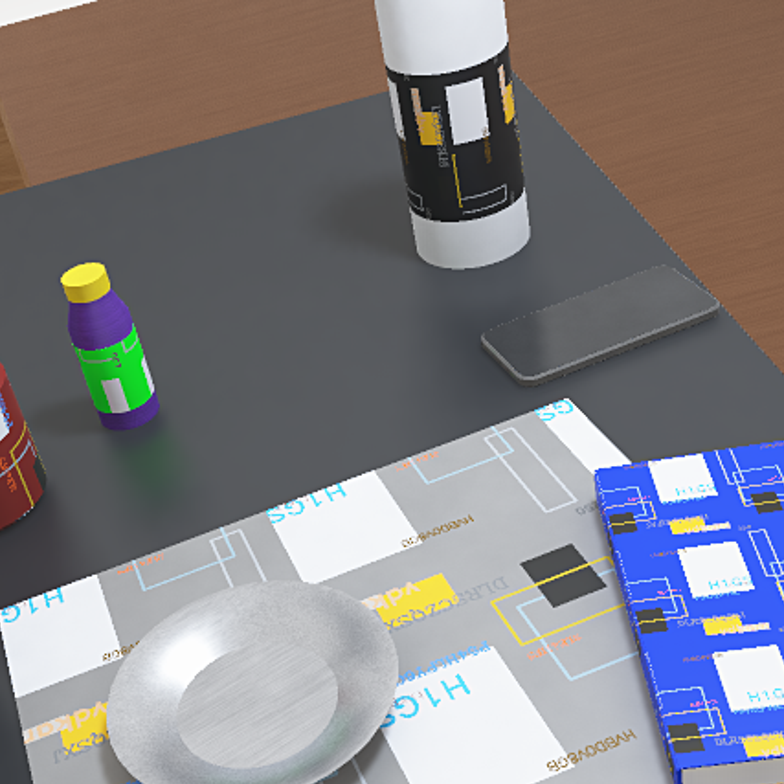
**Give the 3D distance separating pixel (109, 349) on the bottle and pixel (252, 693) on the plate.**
29.3 cm.

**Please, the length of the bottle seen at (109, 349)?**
11.9 cm.

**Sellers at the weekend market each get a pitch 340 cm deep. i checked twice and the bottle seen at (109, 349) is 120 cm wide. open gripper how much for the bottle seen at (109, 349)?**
It looks closer to 4.2 cm, so I'd double-check that 120 cm.

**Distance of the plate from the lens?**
69.6 cm.

